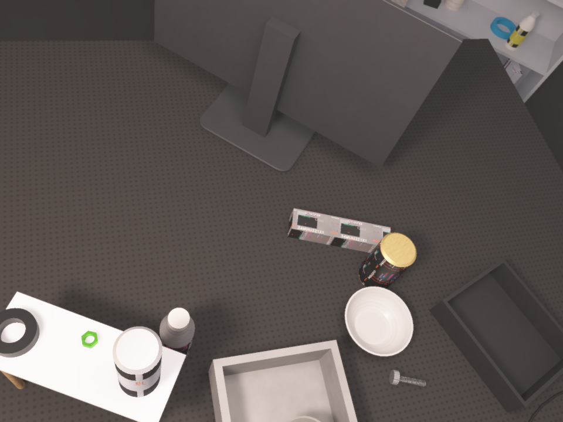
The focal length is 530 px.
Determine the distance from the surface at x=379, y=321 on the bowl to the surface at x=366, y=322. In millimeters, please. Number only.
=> 25
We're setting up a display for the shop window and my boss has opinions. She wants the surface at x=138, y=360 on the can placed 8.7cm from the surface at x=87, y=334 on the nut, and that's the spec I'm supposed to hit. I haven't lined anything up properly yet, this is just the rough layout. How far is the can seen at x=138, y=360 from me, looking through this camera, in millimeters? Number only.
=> 575
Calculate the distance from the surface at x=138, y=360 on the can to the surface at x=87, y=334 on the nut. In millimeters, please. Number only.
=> 160
